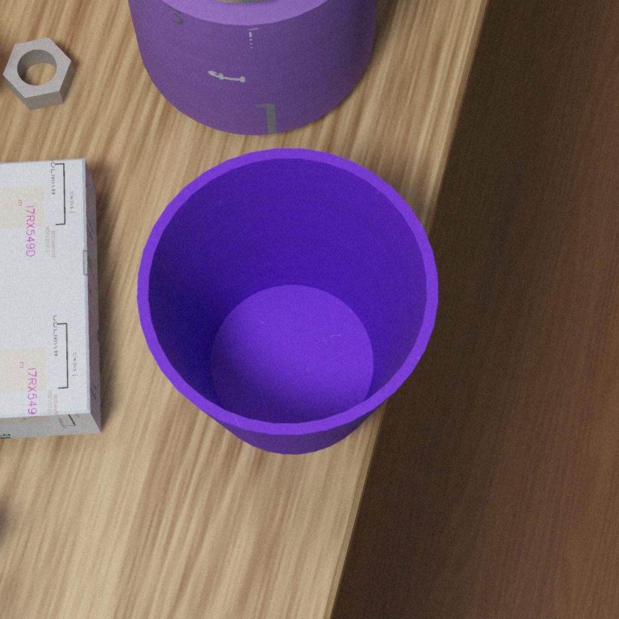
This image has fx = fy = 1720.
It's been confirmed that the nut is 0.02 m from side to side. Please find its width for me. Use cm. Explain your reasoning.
True size: about 2.0 cm (given)
There's nothing to calculate: the width is 2.0 cm.
